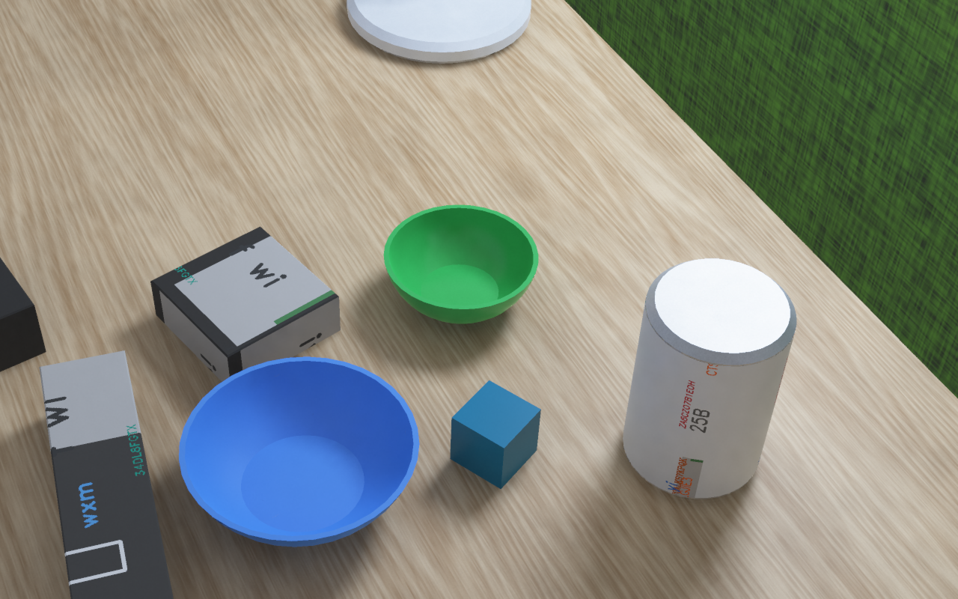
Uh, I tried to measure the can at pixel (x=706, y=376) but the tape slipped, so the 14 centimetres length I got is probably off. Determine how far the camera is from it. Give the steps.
Physical size: about 12.6 cm
Edge pixels: (675, 495), (733, 261)
Apparent size = sqrt((733 - 675)^2 + (495 - 261)^2) = 241 px
Focal length: about 1420 px
Distance = focal length * physical size / apparent size = 1420 * 12.6 / 241 = 74.2 cm
